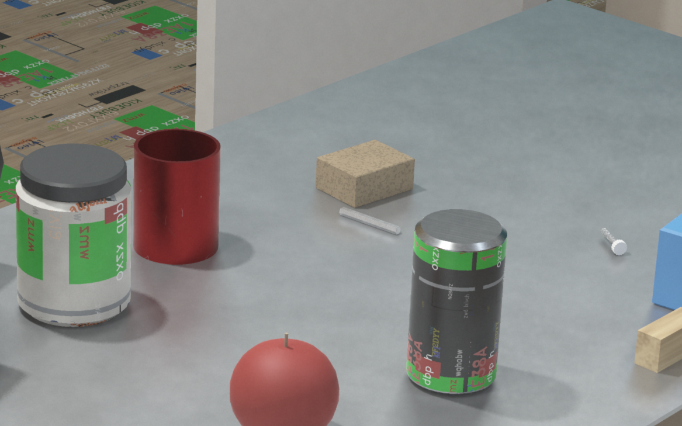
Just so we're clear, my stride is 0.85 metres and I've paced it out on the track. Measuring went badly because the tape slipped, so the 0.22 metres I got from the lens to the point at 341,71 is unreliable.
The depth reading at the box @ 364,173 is 2.04 metres.
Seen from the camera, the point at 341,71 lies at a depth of 3.78 metres.
